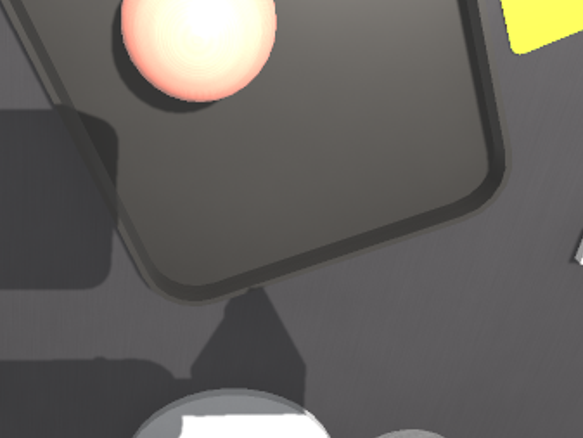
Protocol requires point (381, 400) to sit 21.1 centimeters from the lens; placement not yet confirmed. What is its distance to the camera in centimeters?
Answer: 27.2 centimeters
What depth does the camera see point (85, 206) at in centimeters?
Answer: 22.2 centimeters
